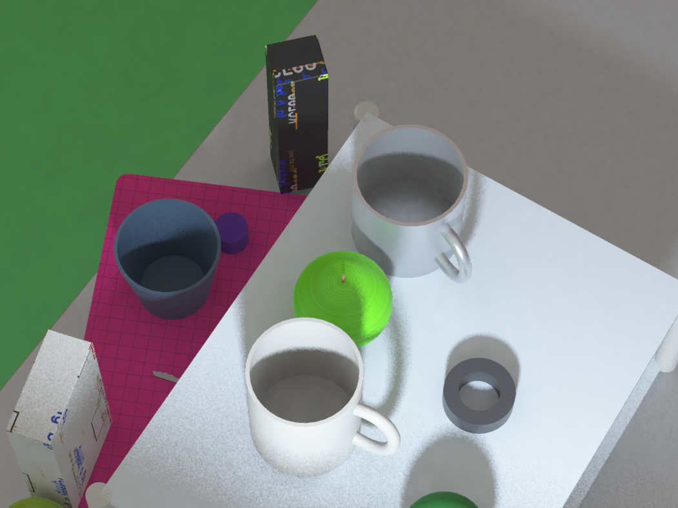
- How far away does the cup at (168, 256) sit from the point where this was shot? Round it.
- 184 cm
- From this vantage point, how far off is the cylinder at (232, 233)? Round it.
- 183 cm
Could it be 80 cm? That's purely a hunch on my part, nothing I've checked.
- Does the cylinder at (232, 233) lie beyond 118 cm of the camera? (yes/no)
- Yes
